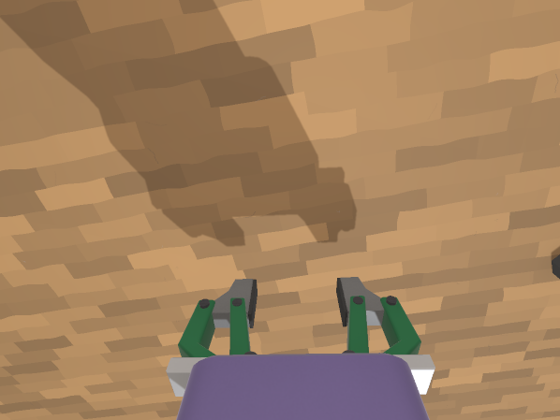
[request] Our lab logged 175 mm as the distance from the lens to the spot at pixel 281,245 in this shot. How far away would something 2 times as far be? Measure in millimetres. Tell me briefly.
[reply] It works out to 350 mm.
